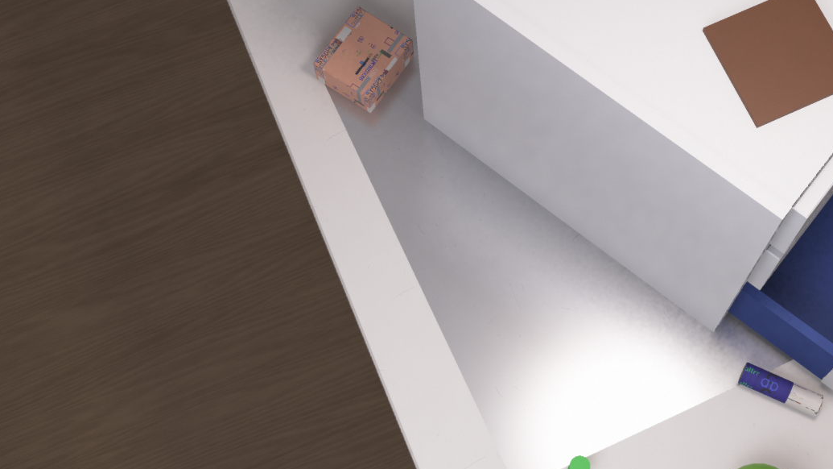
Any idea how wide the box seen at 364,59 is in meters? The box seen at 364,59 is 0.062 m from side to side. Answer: 0.062 m
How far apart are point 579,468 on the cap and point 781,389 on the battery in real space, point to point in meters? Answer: 0.171 m
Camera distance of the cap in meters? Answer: 1.119 m
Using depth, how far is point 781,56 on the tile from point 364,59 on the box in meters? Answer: 0.4 m
